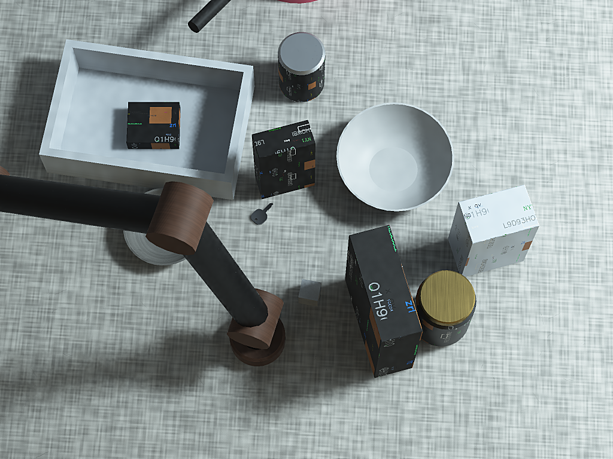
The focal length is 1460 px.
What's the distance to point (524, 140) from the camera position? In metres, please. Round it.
about 2.3 m

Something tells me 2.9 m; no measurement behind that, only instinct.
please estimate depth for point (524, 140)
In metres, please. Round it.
about 2.3 m

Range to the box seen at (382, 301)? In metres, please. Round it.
about 2 m

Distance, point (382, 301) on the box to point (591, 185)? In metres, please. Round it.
about 0.5 m

